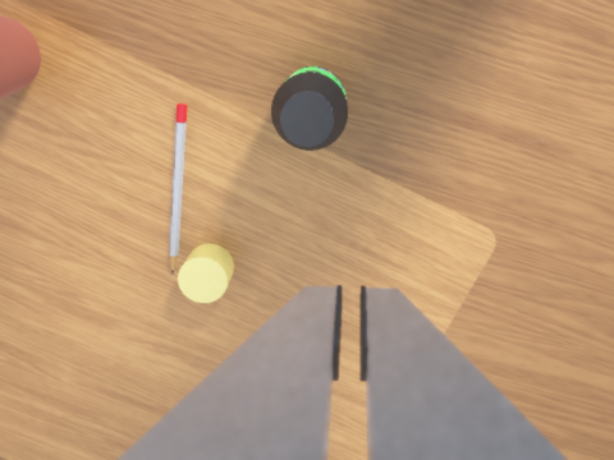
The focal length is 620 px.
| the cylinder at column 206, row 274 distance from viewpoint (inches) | 18 |
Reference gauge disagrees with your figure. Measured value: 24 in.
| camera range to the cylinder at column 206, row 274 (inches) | 24 |
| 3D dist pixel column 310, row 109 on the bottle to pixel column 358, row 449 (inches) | 17 |
